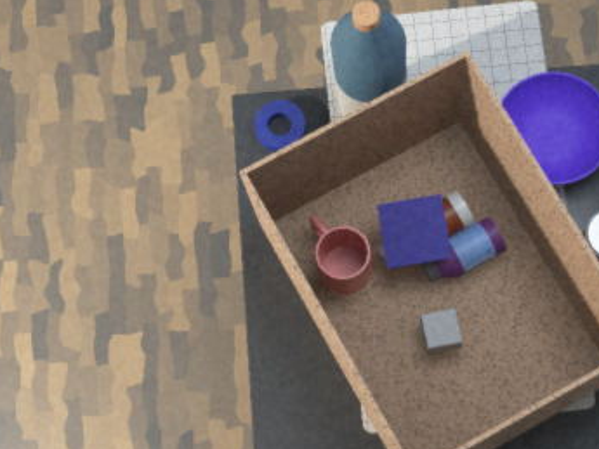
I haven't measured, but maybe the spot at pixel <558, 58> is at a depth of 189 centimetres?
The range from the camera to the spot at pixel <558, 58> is 263 centimetres.
